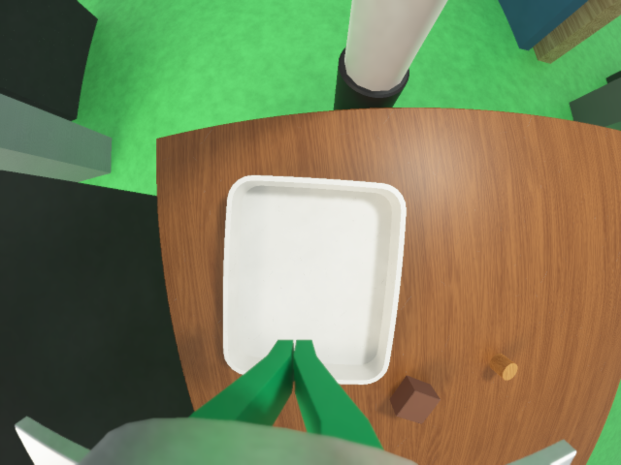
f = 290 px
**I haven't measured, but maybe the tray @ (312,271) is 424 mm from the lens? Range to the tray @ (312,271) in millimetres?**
332 mm

